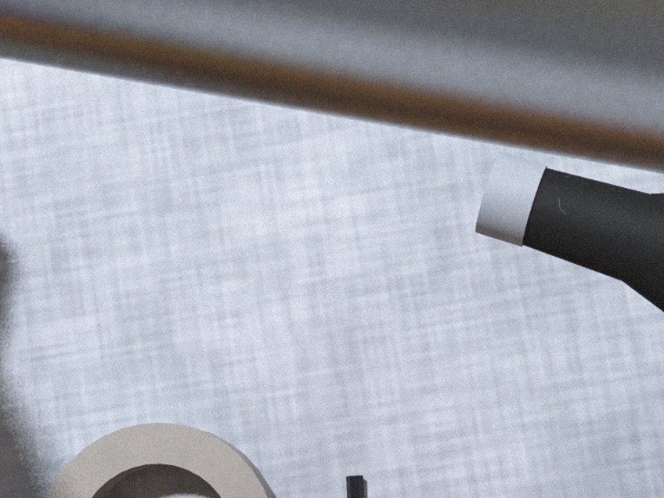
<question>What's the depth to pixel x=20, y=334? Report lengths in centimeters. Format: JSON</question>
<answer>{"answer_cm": 75.4}</answer>
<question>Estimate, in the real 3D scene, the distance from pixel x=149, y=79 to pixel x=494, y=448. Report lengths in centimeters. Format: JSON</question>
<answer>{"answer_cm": 53.6}</answer>
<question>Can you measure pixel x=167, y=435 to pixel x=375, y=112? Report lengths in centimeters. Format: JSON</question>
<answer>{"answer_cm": 52.2}</answer>
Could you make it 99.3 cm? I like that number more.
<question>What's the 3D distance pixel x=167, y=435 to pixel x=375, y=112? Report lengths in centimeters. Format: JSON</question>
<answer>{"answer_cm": 52.2}</answer>
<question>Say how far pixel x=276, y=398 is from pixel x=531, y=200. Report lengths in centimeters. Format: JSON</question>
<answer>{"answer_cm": 26.3}</answer>
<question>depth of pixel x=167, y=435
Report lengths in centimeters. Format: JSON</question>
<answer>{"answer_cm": 71.5}</answer>
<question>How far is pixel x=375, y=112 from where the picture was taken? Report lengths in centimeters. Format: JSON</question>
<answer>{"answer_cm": 21.1}</answer>
